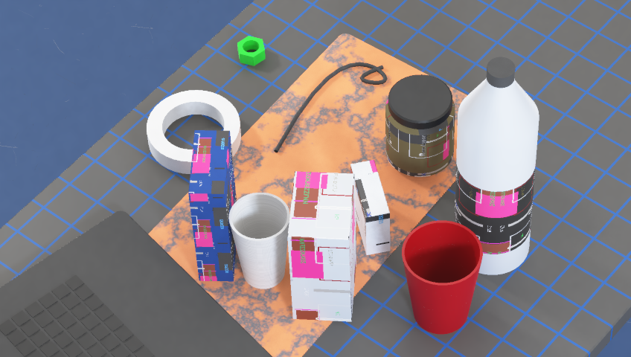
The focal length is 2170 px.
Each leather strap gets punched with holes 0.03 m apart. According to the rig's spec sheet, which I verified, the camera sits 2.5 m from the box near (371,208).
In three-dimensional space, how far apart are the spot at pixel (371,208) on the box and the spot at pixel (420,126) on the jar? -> 0.12 m
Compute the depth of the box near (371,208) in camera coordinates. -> 2.5 m
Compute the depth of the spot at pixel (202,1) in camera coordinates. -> 3.93 m
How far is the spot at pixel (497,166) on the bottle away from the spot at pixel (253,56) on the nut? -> 0.48 m
